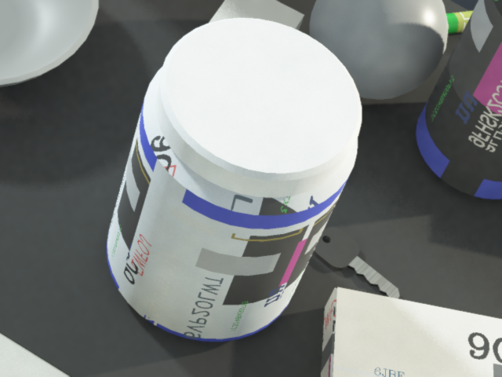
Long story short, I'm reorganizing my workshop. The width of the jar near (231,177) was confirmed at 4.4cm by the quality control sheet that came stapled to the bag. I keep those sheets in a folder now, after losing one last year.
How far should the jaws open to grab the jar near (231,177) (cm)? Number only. 4.4
